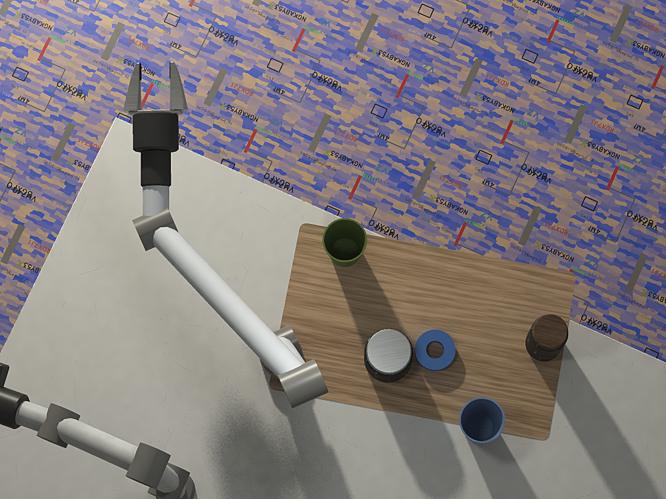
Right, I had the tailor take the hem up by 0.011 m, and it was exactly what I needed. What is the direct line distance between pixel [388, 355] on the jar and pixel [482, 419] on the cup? I get 0.22 m.
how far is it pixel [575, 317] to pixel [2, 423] About 1.47 m apart.
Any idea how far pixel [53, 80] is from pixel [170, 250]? Roughly 1.2 m.
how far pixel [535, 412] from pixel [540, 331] The distance is about 0.19 m.
